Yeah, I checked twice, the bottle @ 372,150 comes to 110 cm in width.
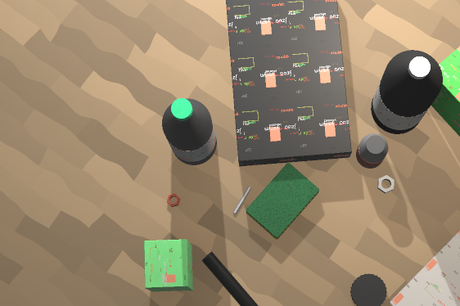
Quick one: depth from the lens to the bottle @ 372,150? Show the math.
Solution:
110 cm can't be right, so I'll go by the picture.
True size ≈ 4.3 cm
Edge pixels: (359, 145), (384, 157)
Apparent size = √((384 − 359)² + (157 − 145)²) = 28 px
Focal length ≈ 1210 px
Distance = focal length × true size ÷ apparent size = 1210 × 4.3 ÷ 28 = 185.8 cm
